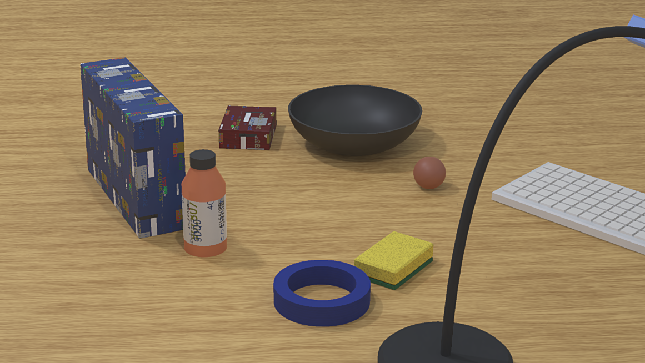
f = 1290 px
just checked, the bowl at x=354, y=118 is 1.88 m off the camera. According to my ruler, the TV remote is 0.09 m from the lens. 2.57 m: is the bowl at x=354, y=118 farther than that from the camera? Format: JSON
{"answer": false}
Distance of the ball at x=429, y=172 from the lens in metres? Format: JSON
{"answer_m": 1.67}
